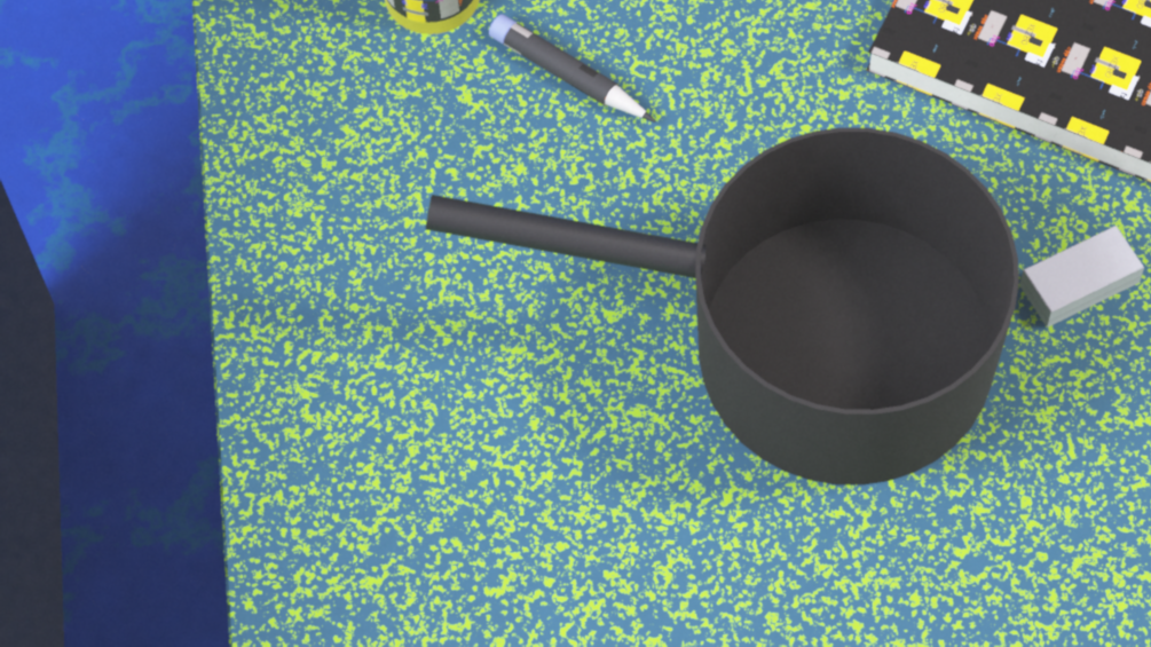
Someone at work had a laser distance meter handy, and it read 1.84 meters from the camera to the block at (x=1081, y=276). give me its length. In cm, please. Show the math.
Depth ≈ 184.0 cm, as given
Opposite edges: (1030, 301), (1133, 251)
Size in pixels = √((1133 − 1030)² + (301 − 251)²) = 114 px
Focal length ≈ 2800 px
True size = depth × size in pixels ÷ focal length = 184.0 × 114 ÷ 2800 = 7.5 cm
